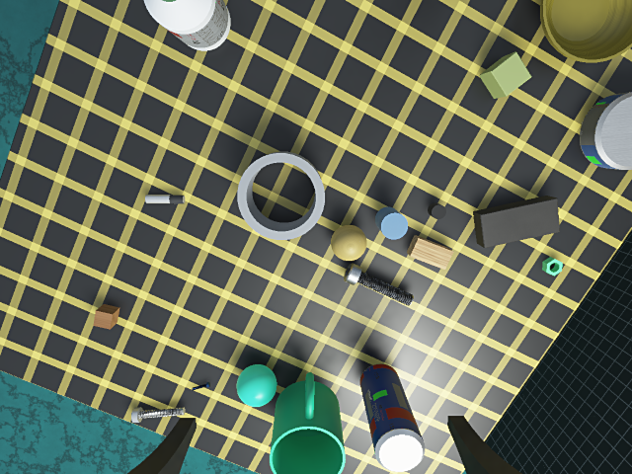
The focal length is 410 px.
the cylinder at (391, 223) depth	0.464 m
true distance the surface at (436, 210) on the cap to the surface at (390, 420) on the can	0.241 m
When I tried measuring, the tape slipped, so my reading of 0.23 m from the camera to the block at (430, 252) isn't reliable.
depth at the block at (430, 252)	0.497 m
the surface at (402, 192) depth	0.498 m
